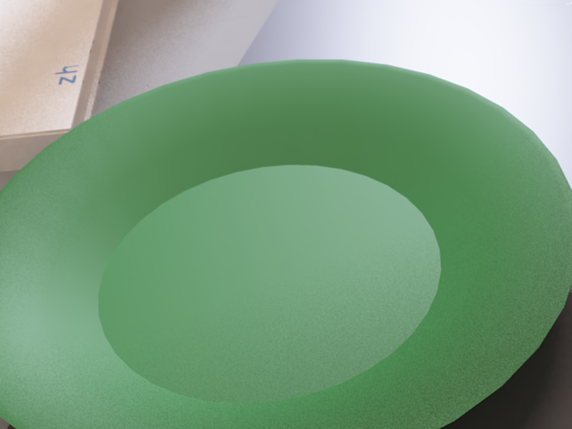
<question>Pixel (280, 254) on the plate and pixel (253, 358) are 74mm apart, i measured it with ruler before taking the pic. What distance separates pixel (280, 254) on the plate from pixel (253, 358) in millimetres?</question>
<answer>74mm</answer>
